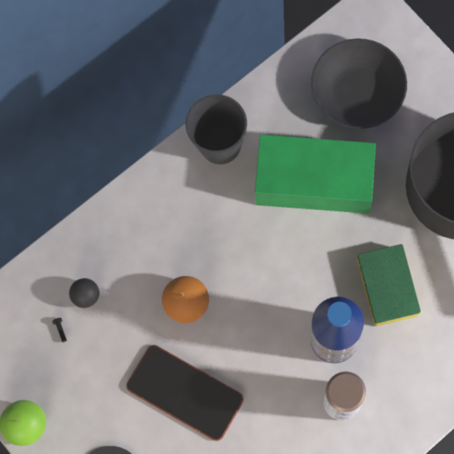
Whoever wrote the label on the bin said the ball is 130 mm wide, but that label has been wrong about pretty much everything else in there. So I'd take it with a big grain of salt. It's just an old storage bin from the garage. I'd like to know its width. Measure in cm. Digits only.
4
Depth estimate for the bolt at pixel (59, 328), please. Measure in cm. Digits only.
166
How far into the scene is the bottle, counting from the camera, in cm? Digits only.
149
